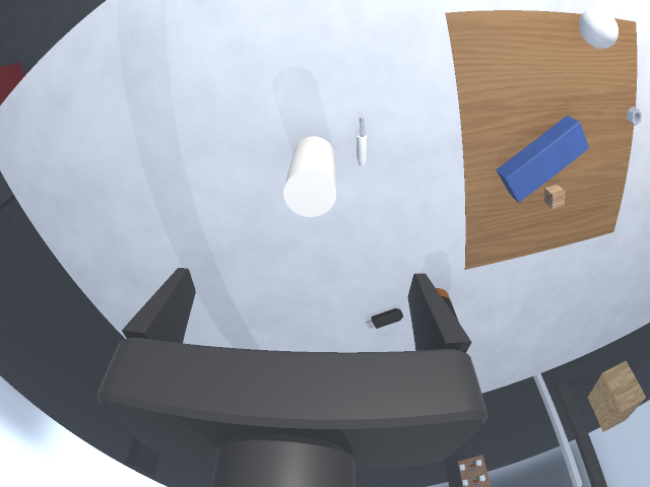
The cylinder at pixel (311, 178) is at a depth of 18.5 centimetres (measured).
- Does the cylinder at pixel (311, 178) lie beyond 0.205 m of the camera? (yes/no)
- no
